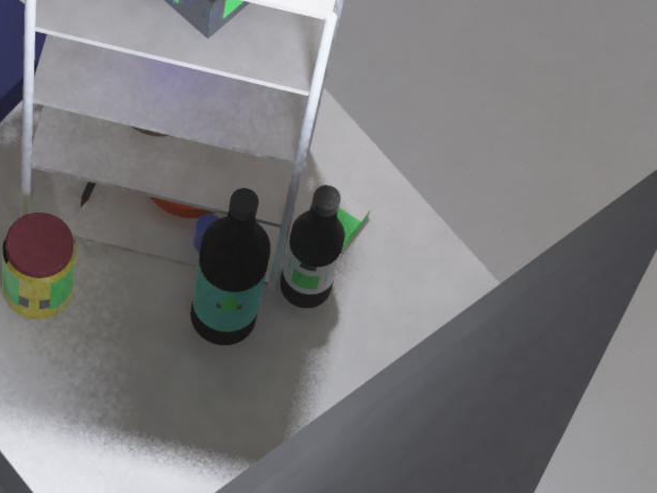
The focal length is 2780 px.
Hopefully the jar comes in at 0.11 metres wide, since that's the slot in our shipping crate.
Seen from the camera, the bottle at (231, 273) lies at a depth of 3 metres.
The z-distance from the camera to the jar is 3.07 metres.
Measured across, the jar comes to 0.08 metres.
